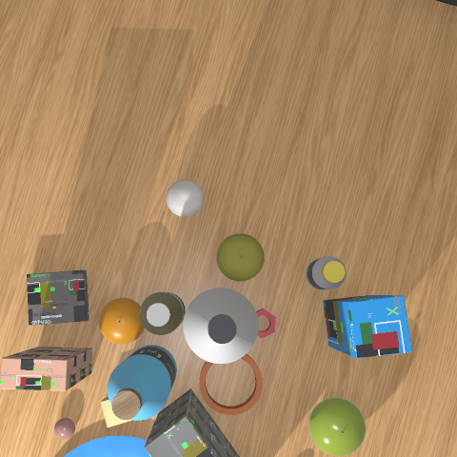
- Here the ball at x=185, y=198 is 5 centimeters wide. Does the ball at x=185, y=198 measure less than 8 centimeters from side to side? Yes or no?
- Yes
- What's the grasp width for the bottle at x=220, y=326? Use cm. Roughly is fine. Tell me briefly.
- 8 centimeters
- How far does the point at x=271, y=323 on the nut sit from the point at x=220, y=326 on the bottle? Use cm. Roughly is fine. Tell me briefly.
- I get 28 centimeters.
